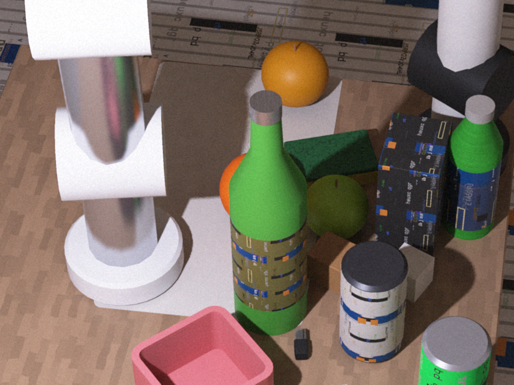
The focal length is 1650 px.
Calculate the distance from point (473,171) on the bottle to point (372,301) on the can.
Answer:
20 cm
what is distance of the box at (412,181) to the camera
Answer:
170 cm
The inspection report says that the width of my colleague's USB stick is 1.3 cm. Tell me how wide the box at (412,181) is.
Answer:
7 cm
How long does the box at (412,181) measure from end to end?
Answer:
14 cm
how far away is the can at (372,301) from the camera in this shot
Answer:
161 cm
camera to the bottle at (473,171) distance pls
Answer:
172 cm
